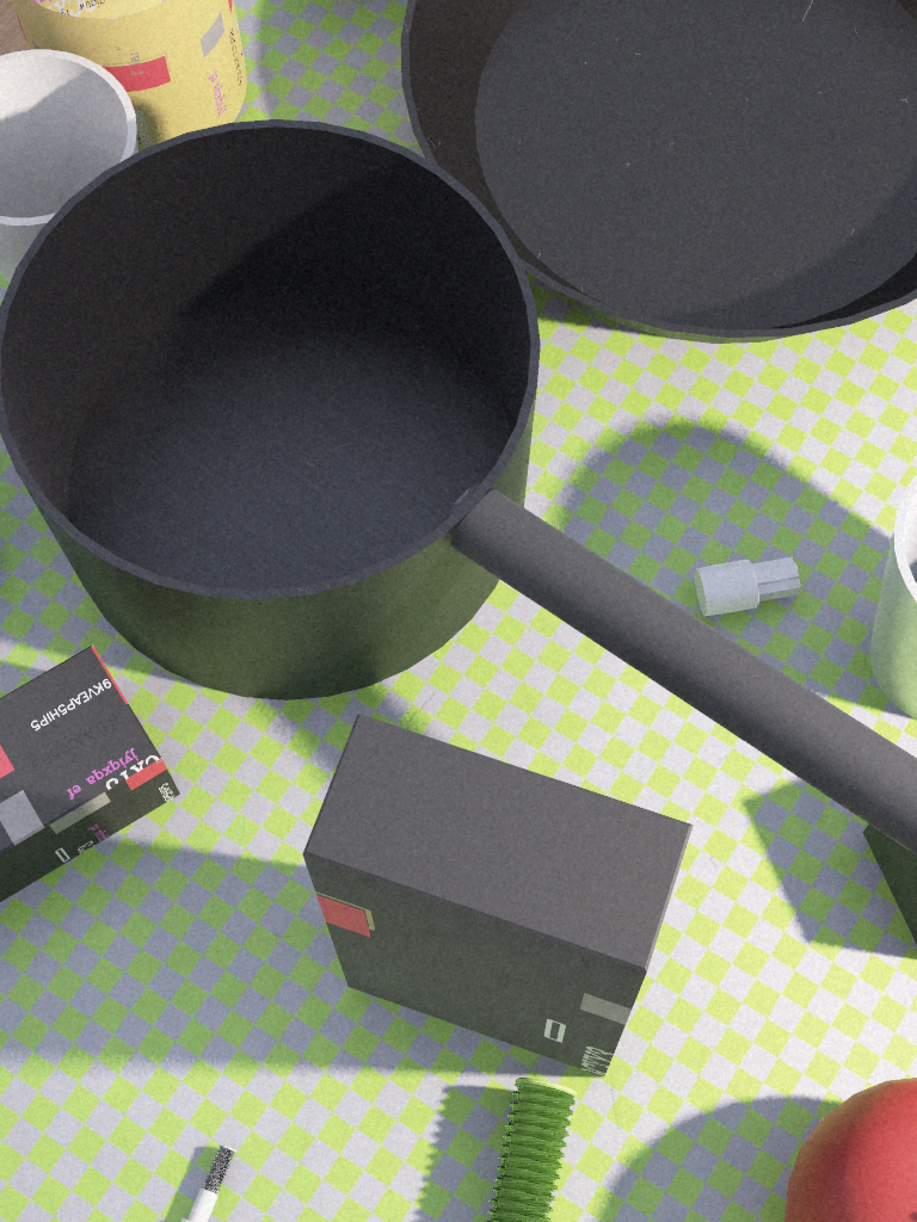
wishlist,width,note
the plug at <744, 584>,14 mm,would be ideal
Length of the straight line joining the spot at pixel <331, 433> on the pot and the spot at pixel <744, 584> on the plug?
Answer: 156 mm
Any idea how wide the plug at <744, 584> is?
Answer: 17 mm
